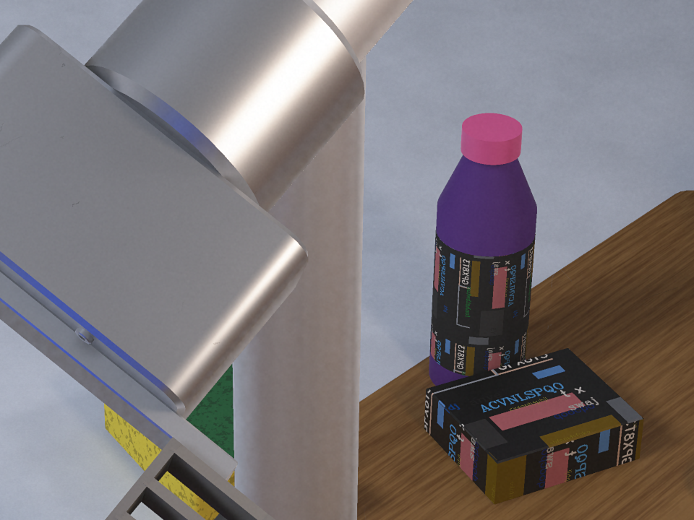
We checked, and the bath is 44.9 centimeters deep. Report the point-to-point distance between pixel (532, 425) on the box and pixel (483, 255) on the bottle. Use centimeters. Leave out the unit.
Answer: 8.8
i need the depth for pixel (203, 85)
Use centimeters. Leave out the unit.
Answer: 55.5
